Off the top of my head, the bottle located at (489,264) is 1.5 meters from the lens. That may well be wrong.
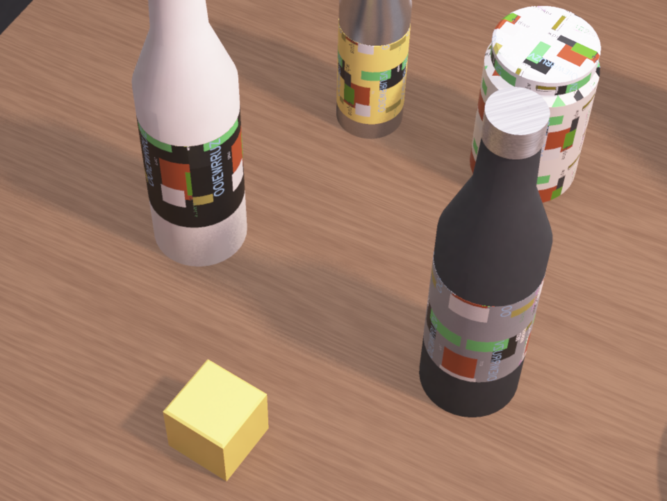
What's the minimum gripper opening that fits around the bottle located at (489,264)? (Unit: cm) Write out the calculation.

Distance ~ 68.1 cm
Opposite edges: (436, 238), (547, 265)
Span in pixels = sqrt((547 - 436)**2 + (265 - 238)**2) = 114 px
Focal length ~ 1330 px
Physical span = distance * span in pixels / focal length = 68.1 * 114 / 1330 = 5.8 cm
